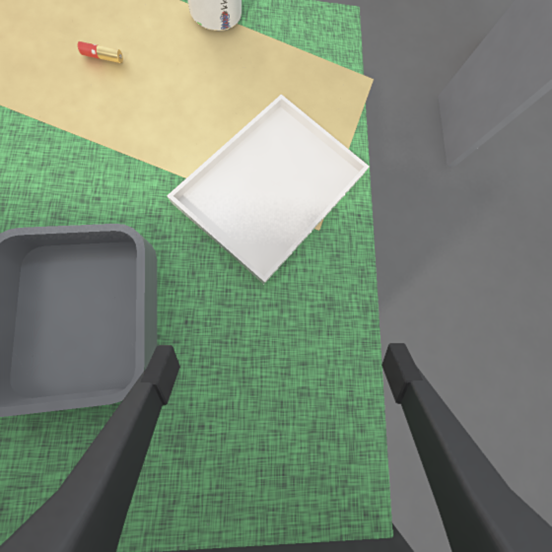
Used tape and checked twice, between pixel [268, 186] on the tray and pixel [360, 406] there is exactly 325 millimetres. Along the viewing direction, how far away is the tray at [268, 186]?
393 millimetres
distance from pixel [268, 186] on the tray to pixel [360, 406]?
325 millimetres
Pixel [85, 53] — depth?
402 millimetres
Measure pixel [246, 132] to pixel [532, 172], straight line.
1949 millimetres
